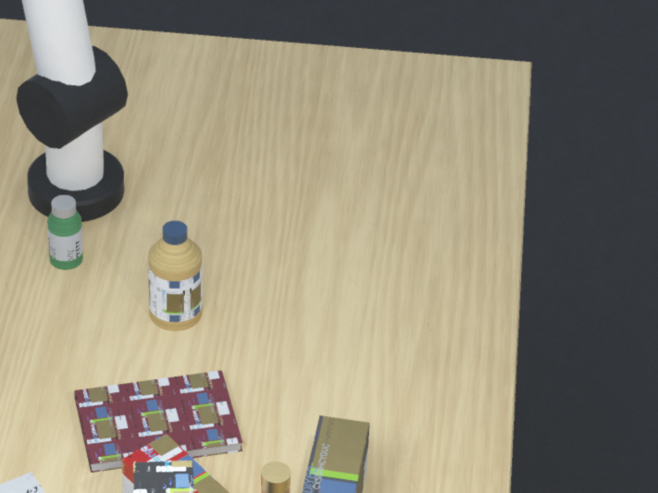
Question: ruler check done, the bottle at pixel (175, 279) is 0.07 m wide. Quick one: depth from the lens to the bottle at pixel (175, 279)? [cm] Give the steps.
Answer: True span = 7.0 cm (your figure)
Edge pixels: (149, 275), (201, 275)
Span in pixels = 201 - 149 = 52 px
Focal length ≈ 2350 px
Distance = focal length · true span / span in pixels = 2350 · 7.0 / 52 = 316.3 cm
